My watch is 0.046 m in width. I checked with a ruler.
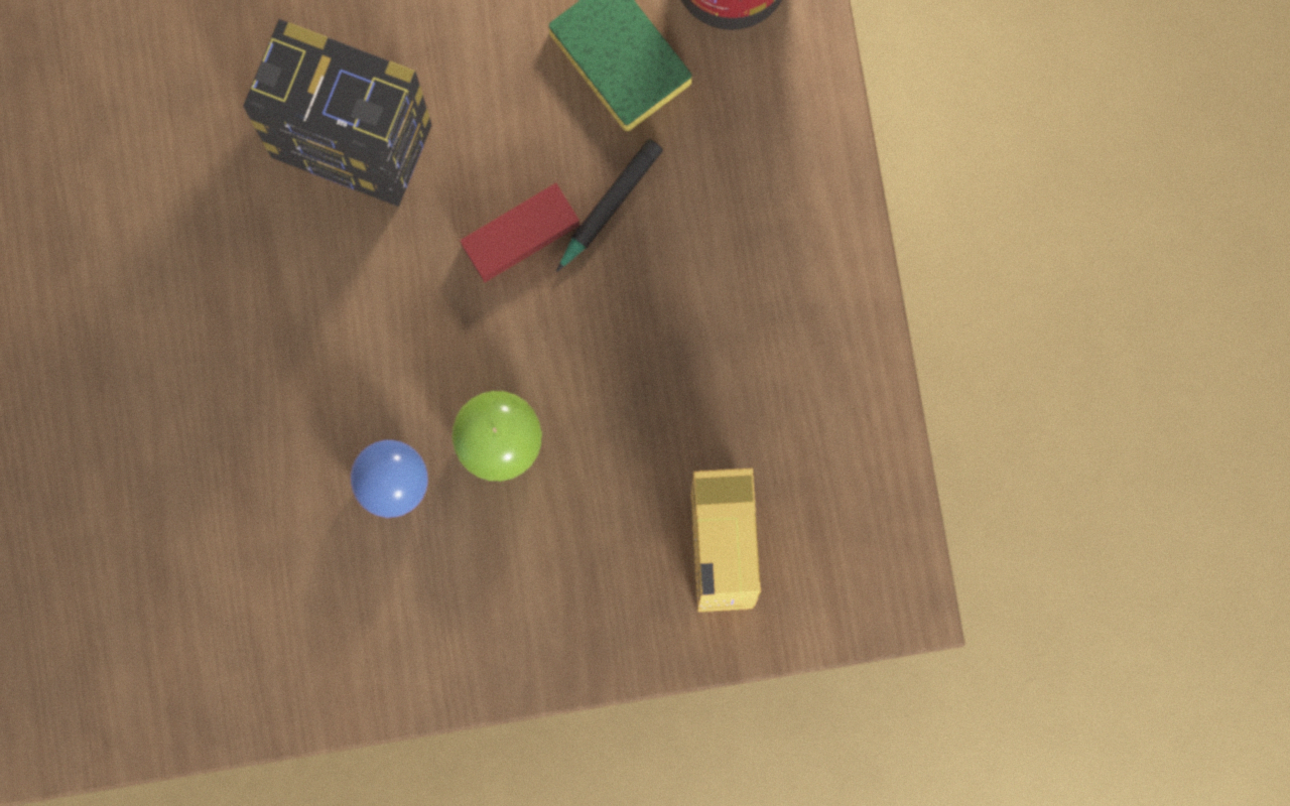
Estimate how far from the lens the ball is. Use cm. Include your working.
Real size ≈ 5.5 cm
Edge pixels: (351, 478), (426, 478)
Size in pixels = 426 - 351 = 75 px
Focal length ≈ 3440 px
Depth = focal length × real size / size in pixels = 3440 × 5.5 / 75 = 252.3 cm
